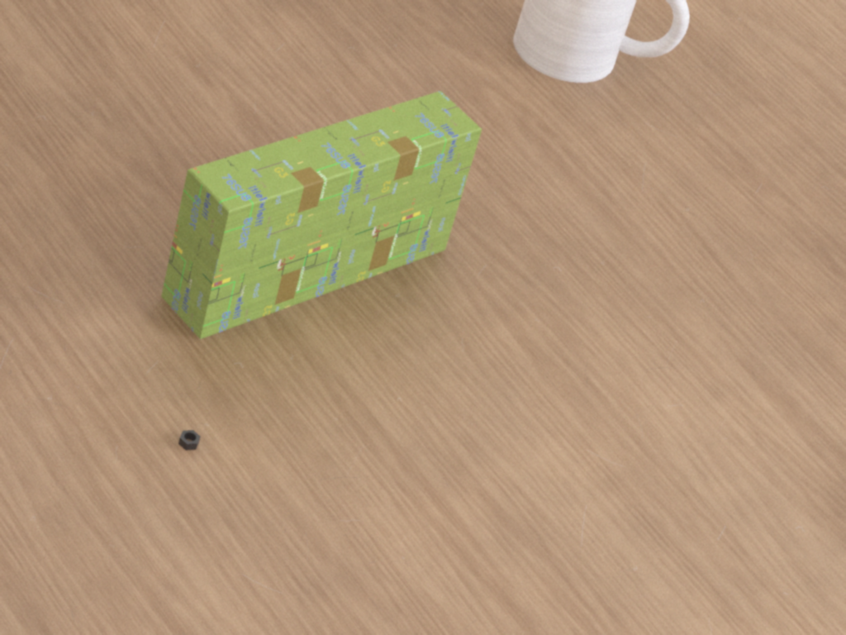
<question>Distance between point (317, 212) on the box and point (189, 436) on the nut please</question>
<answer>Roughly 0.5 ft.</answer>
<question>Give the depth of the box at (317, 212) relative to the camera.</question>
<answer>Its depth is about 4.2 ft.</answer>
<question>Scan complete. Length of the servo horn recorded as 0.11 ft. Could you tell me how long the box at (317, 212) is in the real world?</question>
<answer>around 0.6 ft</answer>
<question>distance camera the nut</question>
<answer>I'd say 4 ft.</answer>
